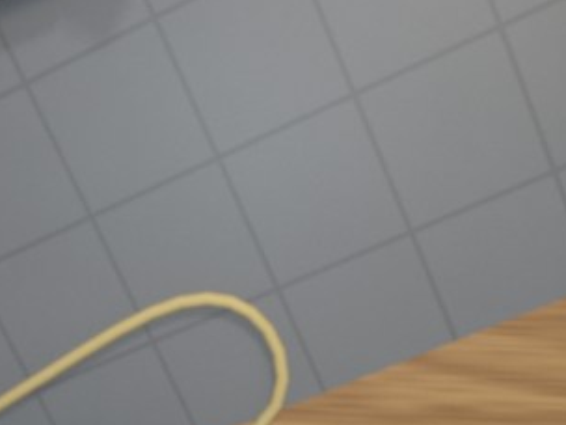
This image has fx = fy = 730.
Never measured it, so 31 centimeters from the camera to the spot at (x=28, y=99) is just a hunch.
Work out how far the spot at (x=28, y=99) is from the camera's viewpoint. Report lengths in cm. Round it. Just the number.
23

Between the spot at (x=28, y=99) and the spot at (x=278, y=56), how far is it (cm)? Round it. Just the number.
8

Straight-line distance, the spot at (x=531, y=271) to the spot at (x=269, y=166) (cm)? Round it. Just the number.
9

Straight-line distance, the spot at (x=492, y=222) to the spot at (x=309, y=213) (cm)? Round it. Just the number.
6

